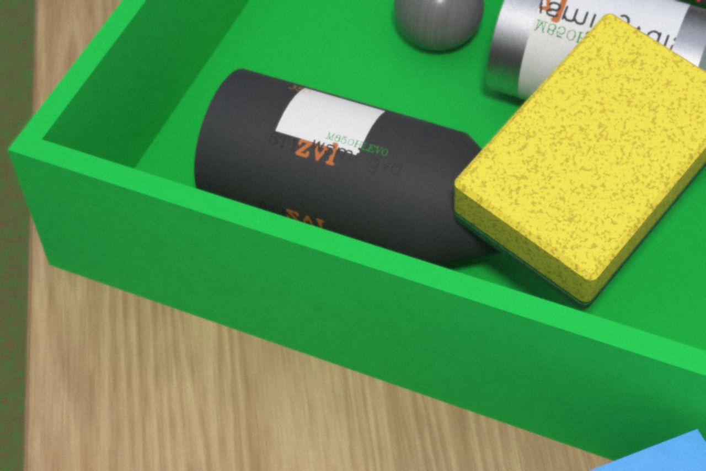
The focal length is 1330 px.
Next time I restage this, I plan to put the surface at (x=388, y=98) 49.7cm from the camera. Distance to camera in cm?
~62.2cm

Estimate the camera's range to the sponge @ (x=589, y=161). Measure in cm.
~49.2cm

